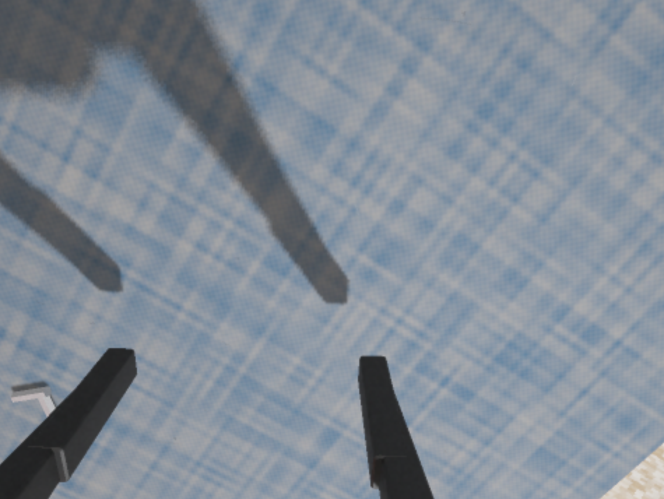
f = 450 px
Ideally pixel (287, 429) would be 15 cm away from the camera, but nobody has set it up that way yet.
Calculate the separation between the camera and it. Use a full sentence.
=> The range from the camera to pixel (287, 429) is 18.5 cm.
